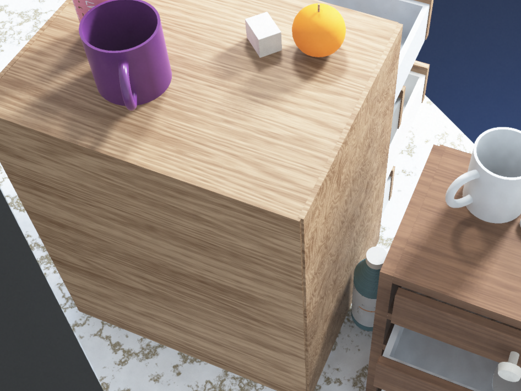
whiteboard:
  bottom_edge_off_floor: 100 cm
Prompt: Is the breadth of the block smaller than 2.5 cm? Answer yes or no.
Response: No.

